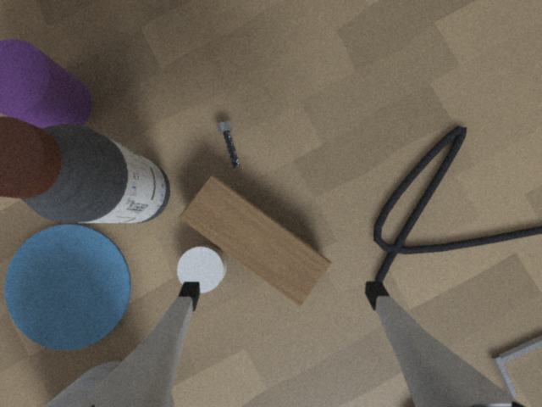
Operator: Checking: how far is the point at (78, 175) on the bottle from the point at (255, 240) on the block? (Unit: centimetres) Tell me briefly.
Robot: About 12.2 cm.
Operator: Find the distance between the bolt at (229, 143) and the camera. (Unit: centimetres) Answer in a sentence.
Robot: The depth is 29.9 cm.
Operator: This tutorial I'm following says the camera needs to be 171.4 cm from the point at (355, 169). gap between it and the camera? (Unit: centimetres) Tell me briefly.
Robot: Maybe 30.7 cm.
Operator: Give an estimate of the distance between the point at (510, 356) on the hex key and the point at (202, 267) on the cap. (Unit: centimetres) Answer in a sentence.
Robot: It comes to 23.4 cm.
